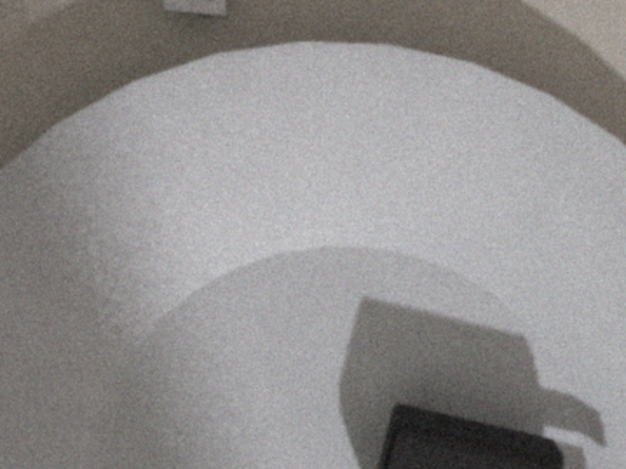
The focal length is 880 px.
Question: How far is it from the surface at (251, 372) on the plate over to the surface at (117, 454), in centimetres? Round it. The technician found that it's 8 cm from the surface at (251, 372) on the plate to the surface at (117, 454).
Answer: It's 8 cm, as stated.

